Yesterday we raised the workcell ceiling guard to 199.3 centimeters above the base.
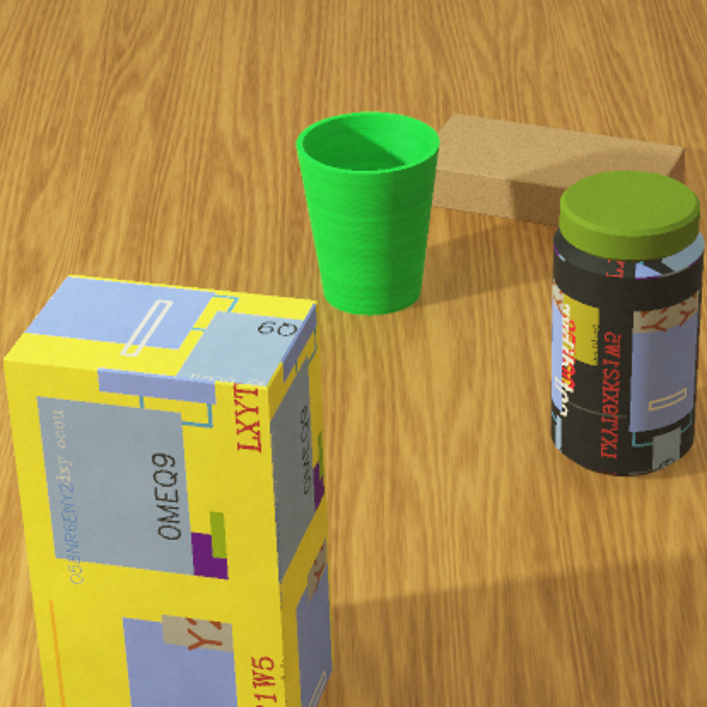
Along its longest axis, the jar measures 13.2 centimeters.
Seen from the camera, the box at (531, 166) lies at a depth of 123.2 centimeters.
